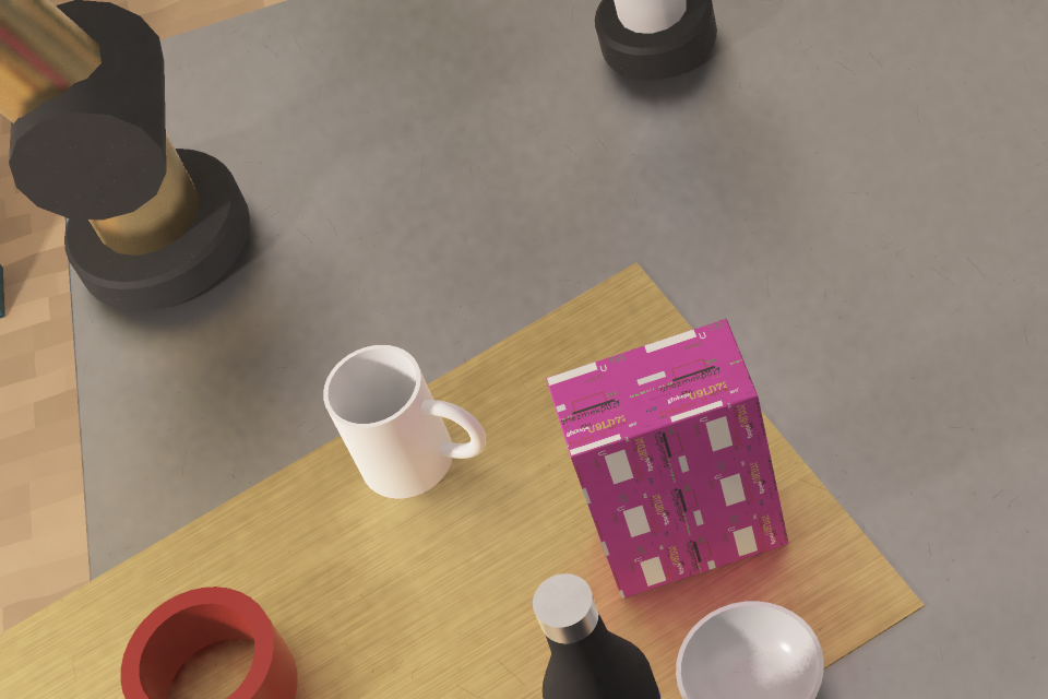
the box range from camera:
107.9 cm
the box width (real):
11 cm
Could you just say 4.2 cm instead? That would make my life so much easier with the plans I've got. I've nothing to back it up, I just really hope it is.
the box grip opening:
11 cm
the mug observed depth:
121.7 cm
